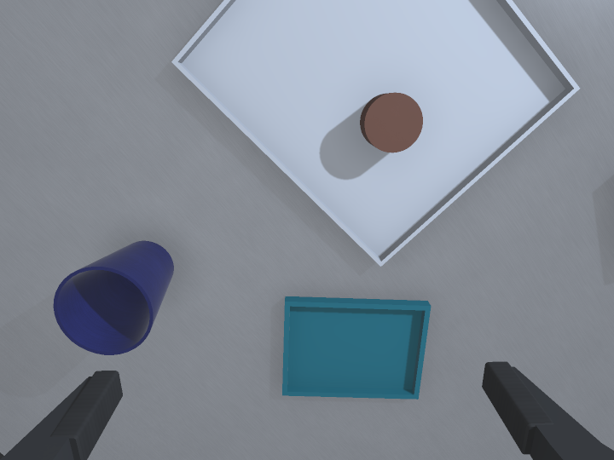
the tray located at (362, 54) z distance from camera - 40.6 centimeters.
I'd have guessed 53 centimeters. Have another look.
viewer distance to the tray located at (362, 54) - 40.6 centimeters.
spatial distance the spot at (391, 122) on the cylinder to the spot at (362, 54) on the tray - 7.3 centimeters.
